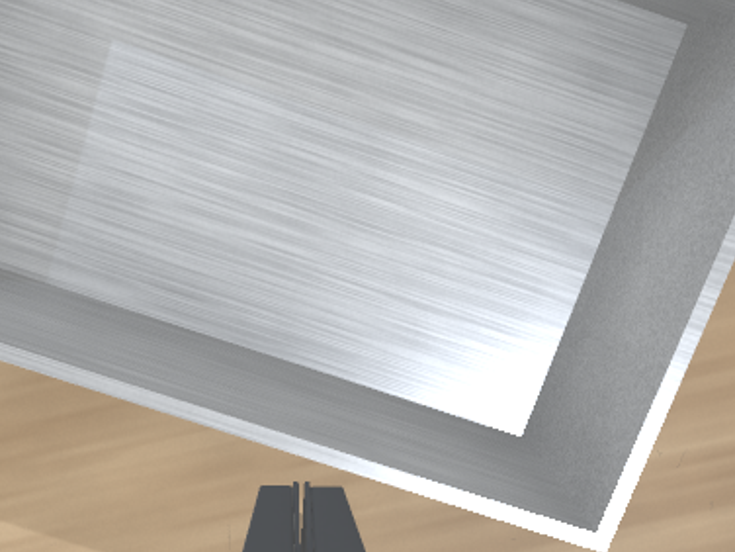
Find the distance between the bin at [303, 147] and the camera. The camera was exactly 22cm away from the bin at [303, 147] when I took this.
22cm
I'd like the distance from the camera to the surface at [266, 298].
22.5cm
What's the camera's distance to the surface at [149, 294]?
22.2cm
